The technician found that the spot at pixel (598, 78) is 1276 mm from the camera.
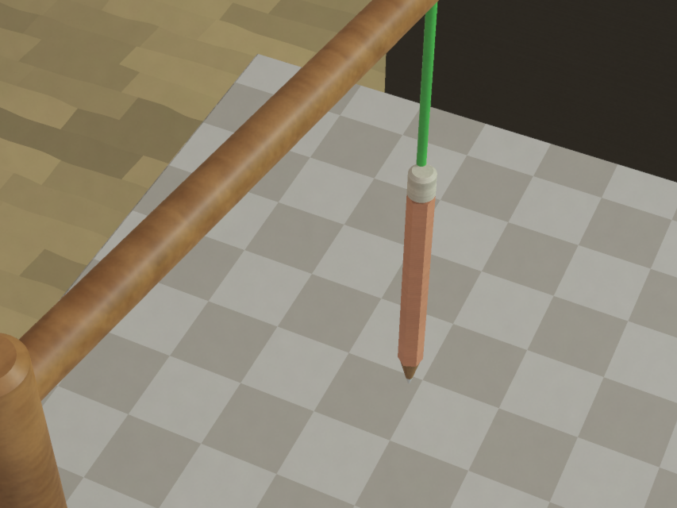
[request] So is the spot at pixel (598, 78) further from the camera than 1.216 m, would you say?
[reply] Yes.
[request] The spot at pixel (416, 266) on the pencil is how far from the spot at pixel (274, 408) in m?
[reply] 0.396 m.
